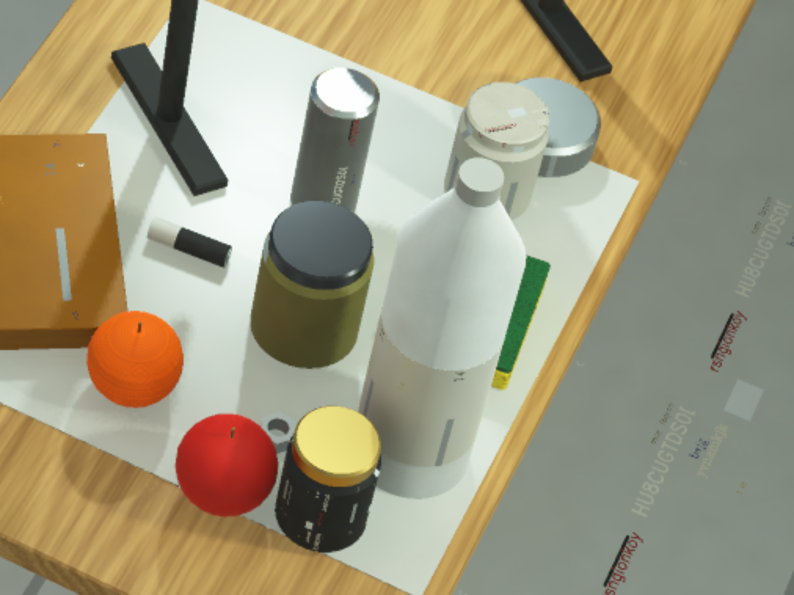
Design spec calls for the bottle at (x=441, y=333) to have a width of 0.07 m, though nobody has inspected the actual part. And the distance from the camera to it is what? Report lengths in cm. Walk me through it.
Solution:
Actual size ≈ 8.6 cm
Edges: (381, 312), (503, 342)
Apparent size = sqrt((503 - 381)^2 + (342 - 312)^2) = 126 px
Focal length ≈ 2950 px
Depth = focal length * actual size / apparent size = 2950 * 8.6 / 126 = 201.3 cm
